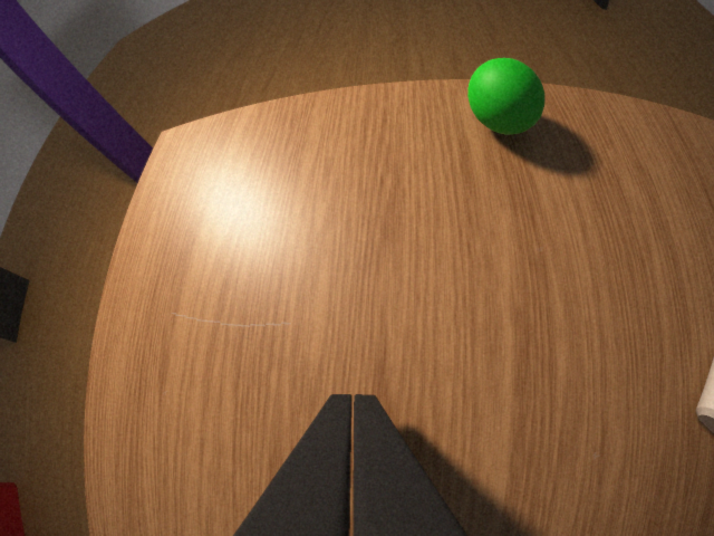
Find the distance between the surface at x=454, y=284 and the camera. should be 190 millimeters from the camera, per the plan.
125 millimeters
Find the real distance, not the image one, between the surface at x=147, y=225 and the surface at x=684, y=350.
310 millimeters
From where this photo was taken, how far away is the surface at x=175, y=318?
147 millimeters
